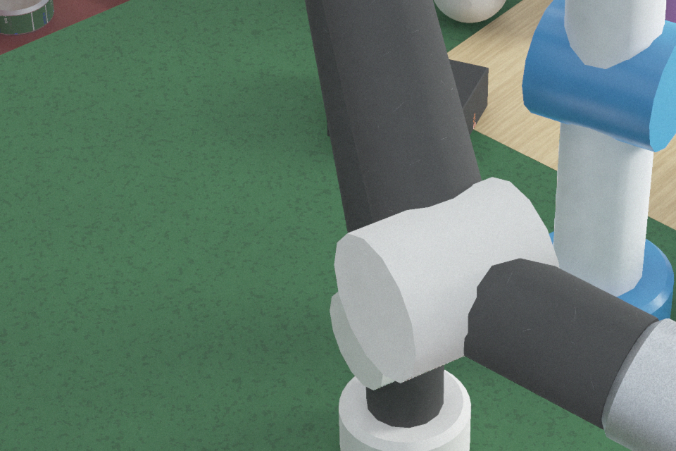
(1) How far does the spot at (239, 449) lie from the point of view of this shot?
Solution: Roughly 44.5 in
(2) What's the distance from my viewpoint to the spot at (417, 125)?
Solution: Roughly 28.6 in
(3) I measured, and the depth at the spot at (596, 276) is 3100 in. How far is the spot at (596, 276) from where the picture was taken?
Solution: Roughly 45.5 in. The 3100 in figure must have the wrong number or unit.
